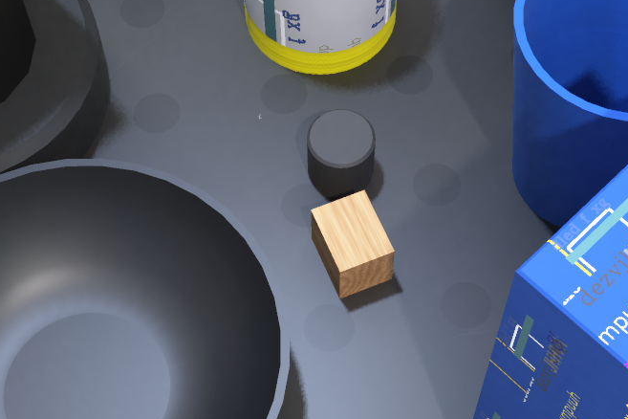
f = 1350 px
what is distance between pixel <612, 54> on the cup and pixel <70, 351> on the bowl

22 centimeters.

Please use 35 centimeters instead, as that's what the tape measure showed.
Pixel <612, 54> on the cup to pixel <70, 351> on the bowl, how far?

35 centimeters.

